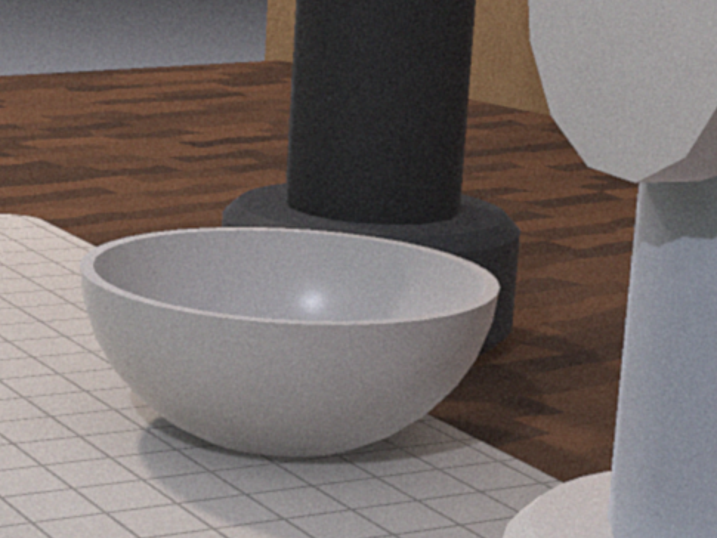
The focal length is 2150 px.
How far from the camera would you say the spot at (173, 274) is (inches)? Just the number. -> 21
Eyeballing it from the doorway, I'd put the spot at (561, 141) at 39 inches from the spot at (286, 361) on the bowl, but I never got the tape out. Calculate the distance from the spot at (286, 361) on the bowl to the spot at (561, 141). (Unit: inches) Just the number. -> 20
